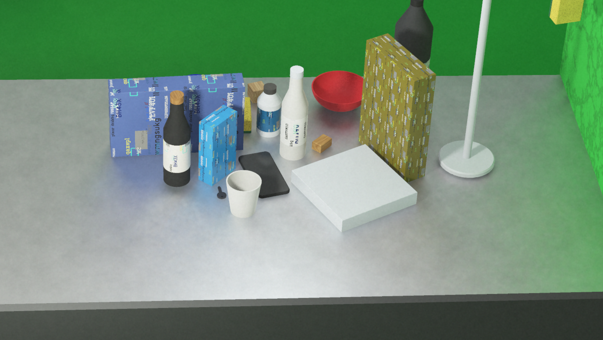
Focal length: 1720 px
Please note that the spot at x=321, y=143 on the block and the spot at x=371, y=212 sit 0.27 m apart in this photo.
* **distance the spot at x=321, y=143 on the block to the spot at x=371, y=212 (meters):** 0.27
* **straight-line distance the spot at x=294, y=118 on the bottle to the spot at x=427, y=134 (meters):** 0.3
